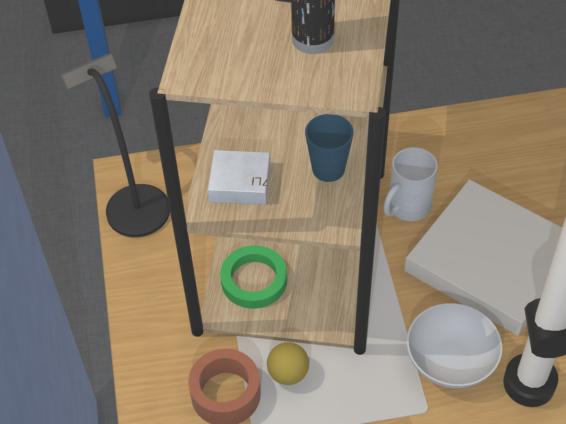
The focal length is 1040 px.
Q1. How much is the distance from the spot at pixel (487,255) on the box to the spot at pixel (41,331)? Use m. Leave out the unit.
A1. 0.84

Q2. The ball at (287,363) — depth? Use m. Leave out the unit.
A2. 1.59

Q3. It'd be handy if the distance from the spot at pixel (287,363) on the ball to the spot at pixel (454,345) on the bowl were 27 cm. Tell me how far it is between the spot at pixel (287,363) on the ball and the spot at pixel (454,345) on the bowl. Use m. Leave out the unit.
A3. 0.28

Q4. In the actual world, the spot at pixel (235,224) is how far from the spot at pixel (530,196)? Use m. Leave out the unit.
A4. 0.64

